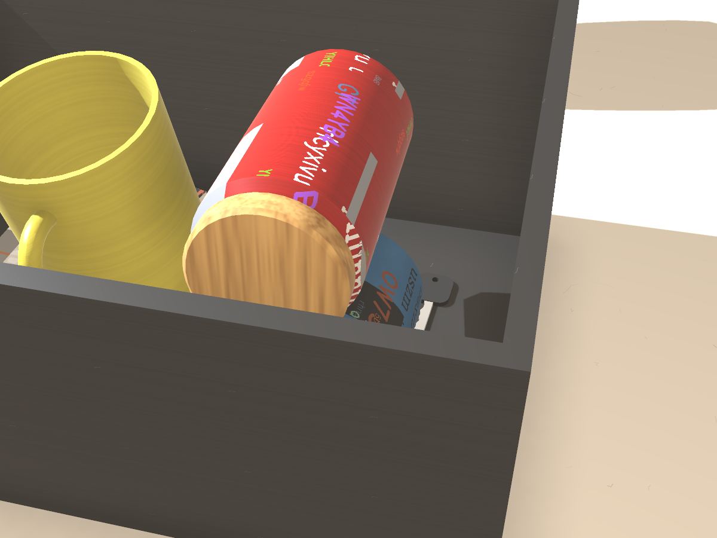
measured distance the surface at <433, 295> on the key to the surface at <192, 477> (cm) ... 20.5
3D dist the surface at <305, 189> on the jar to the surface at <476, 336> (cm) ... 20.4
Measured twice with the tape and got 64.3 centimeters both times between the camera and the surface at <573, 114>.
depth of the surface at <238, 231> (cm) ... 33
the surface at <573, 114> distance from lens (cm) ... 64.3
